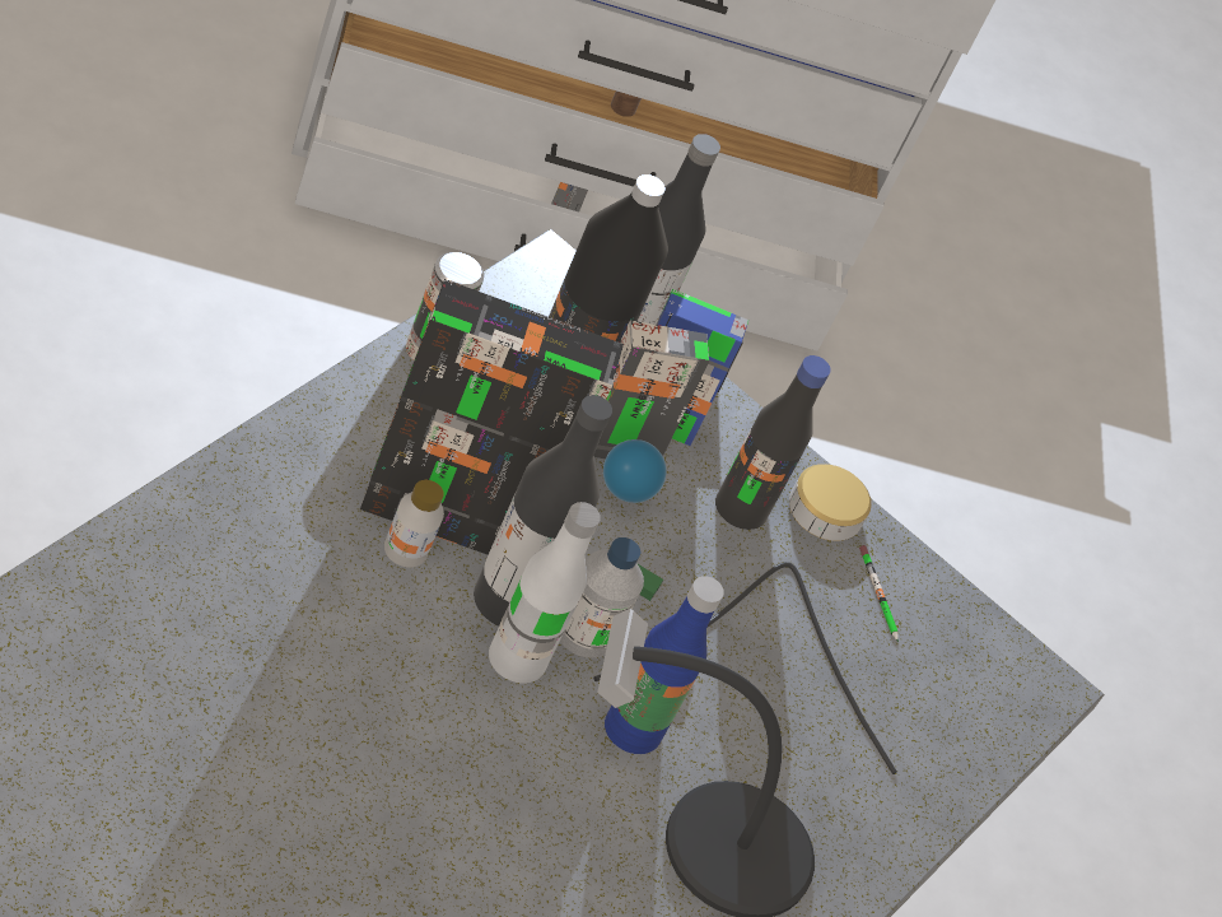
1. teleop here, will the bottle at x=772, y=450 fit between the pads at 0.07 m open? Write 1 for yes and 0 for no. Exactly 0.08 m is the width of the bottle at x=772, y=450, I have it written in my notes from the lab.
0
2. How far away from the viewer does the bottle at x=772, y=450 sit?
The depth is 3.9 m.
